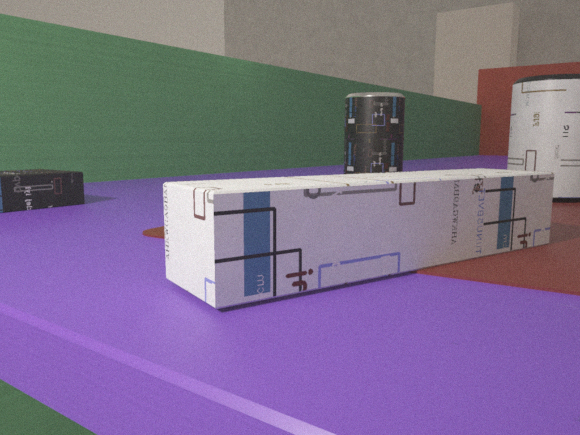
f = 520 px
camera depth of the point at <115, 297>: 18.2 centimetres
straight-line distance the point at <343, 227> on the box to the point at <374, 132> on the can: 44.6 centimetres
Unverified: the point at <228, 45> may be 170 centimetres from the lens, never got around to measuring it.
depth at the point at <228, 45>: 526.7 centimetres
